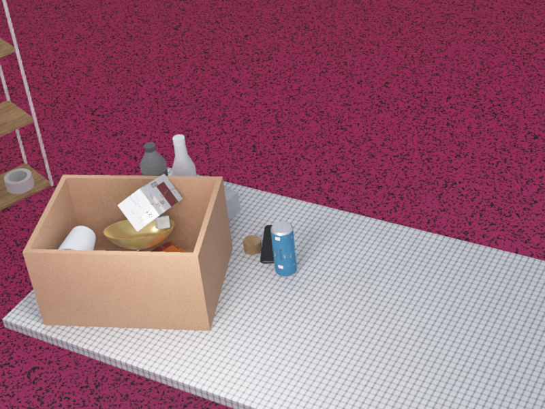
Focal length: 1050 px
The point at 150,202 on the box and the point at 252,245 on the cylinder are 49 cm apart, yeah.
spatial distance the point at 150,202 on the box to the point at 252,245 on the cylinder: 49 cm
